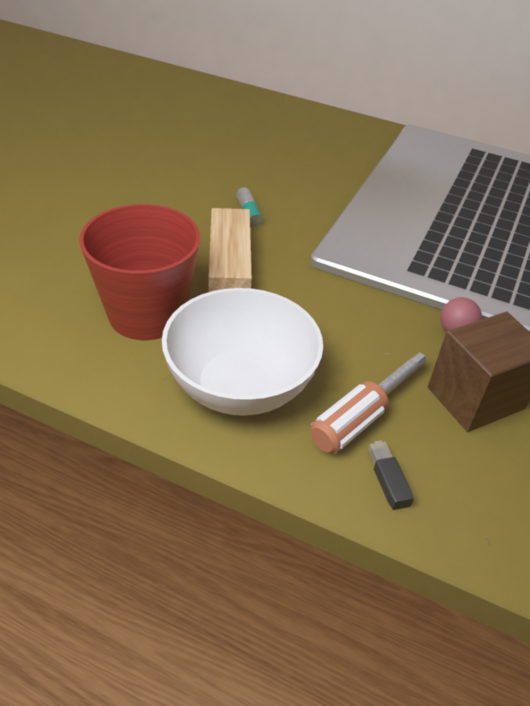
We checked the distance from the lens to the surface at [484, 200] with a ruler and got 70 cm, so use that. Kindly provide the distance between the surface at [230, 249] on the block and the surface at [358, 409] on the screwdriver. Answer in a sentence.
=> I get 19.8 cm.
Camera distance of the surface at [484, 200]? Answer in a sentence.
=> You said it's 70 cm.
